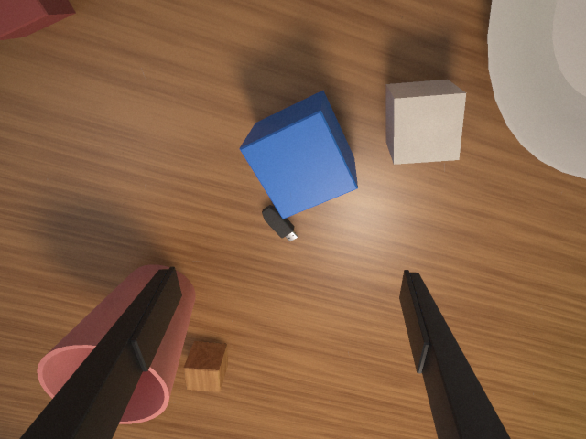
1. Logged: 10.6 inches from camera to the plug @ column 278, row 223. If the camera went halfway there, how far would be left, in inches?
5.3
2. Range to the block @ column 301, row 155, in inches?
7.8
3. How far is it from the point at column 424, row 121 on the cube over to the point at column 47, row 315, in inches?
14
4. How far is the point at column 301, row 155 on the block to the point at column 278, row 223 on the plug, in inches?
3.2
